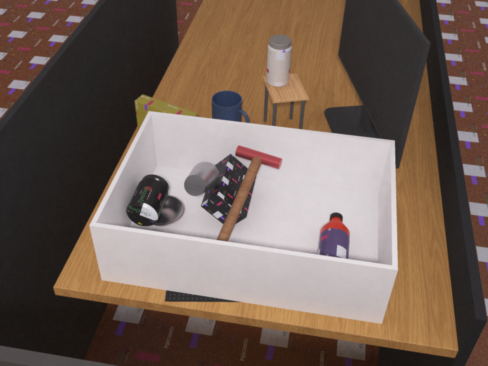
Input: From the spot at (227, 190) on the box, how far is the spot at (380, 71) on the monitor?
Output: around 0.5 meters
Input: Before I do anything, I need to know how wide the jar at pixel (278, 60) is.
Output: around 0.06 meters
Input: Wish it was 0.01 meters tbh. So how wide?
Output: around 0.06 meters
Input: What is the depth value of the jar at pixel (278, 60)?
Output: around 1.53 meters
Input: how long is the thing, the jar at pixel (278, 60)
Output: around 0.14 meters
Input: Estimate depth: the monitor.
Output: around 1.49 meters
